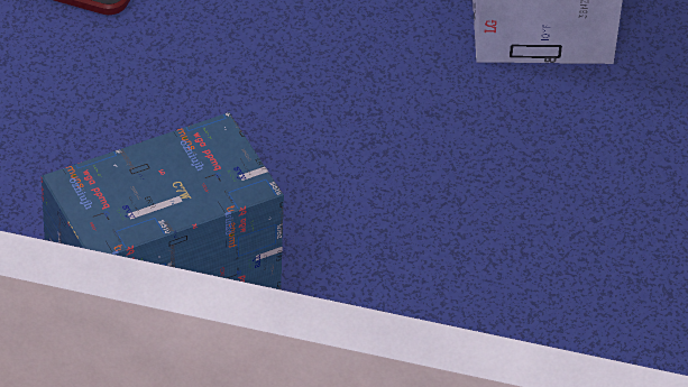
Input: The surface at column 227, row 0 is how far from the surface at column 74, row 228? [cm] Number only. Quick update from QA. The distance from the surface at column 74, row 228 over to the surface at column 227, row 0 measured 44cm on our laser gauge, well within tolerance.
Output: 44
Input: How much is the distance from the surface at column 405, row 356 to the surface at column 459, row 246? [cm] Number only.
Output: 68.8
